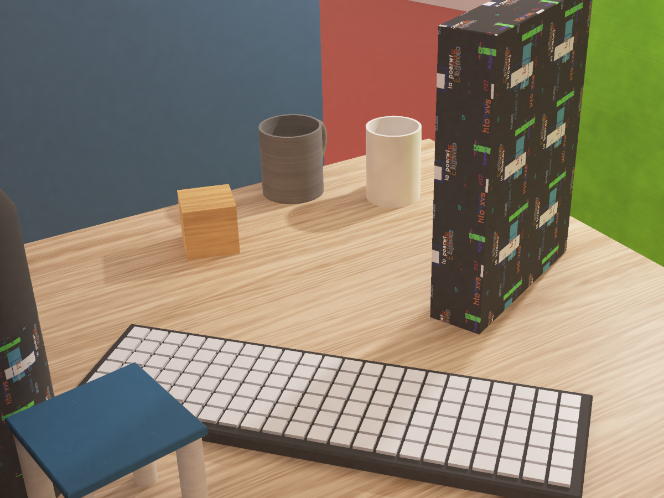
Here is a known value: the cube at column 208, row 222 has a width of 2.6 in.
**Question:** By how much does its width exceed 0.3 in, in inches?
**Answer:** That comes to 2.3 in.

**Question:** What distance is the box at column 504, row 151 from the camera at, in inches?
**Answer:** Depth: 36.7 in.

